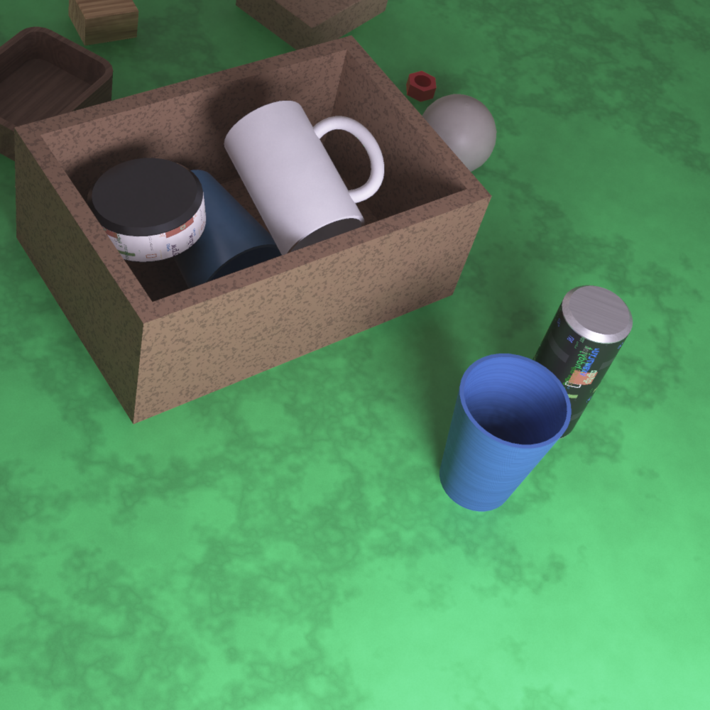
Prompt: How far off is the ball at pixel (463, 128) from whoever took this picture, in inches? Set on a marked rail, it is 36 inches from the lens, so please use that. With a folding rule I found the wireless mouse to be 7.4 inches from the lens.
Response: 36 inches

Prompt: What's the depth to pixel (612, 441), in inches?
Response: about 32.9 inches

